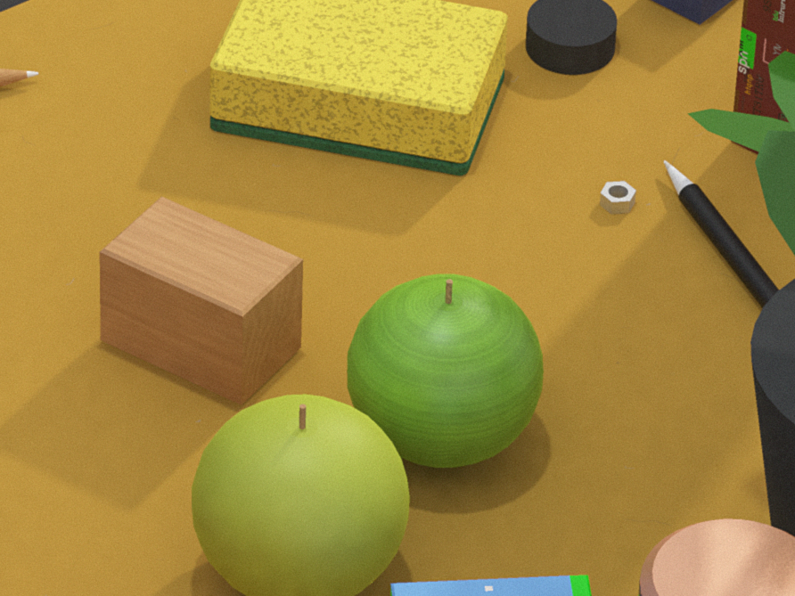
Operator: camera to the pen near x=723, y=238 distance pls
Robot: about 1.99 m
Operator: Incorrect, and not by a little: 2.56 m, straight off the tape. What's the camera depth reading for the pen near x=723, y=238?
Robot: 2.56 m
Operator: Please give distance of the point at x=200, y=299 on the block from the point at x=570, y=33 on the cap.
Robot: about 0.34 m
